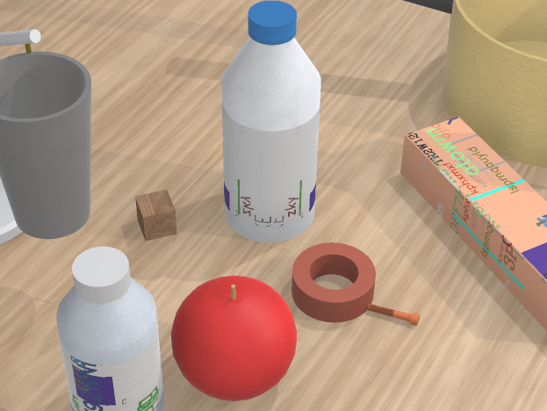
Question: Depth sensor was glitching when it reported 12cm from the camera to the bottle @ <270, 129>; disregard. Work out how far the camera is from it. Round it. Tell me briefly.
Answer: Around 72cm.

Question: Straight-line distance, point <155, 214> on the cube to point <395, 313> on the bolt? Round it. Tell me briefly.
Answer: Just about 18cm.

